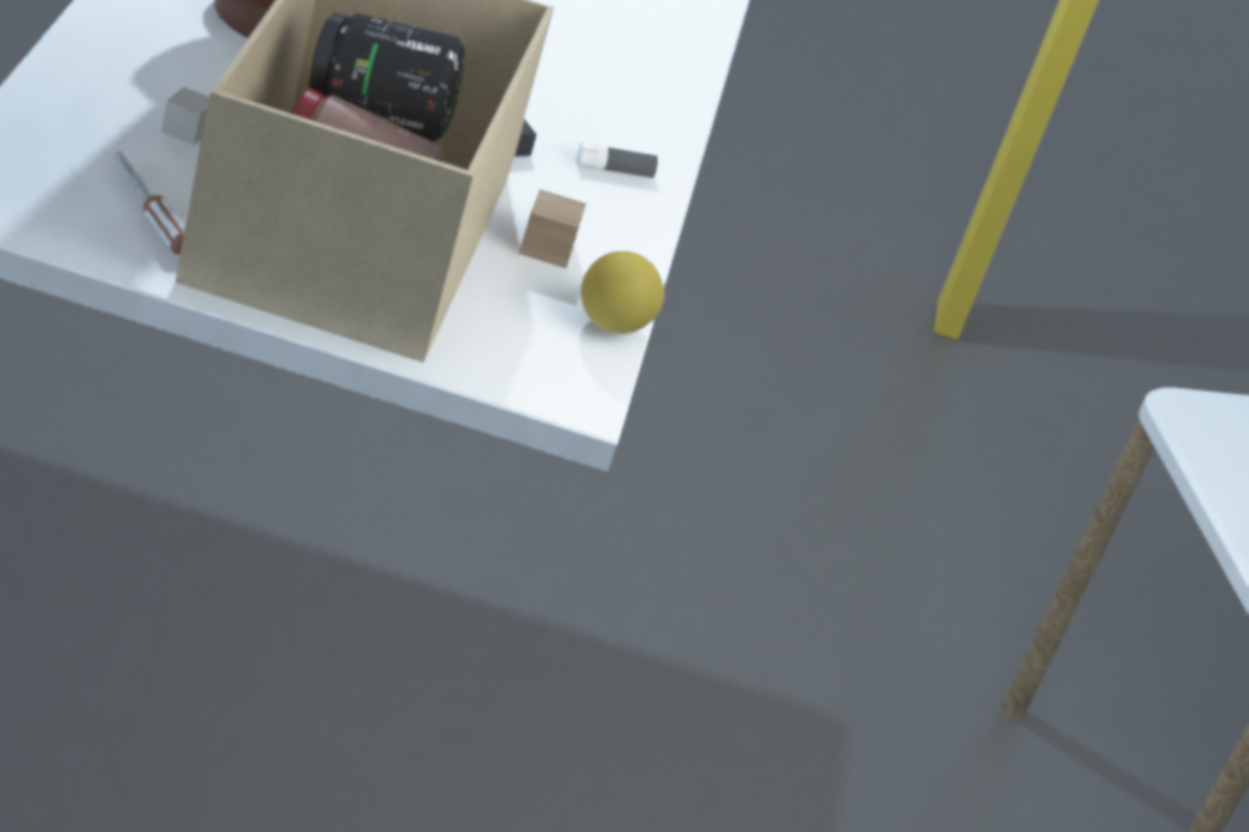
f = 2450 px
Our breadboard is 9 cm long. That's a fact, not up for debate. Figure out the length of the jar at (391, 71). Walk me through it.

Distance from the camera ≈ 192.1 cm
Opposite edges: (314, 56), (459, 92)
Size in pixels = √((459 - 314)² + (92 - 56)²) = 149 px
Real size = distance from the camera · size in pixels / focal length = 192.1 · 149 / 2450 = 11.7 cm
